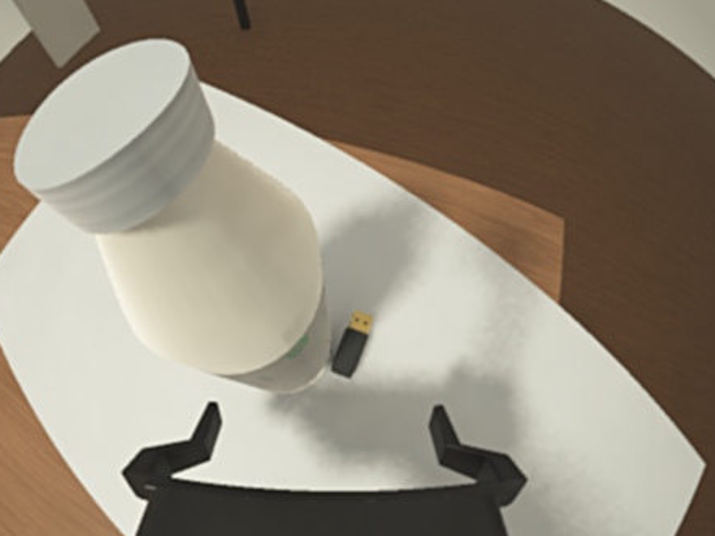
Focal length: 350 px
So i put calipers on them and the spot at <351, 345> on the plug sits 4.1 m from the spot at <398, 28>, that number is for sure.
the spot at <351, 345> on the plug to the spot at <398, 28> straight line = 4.1 m
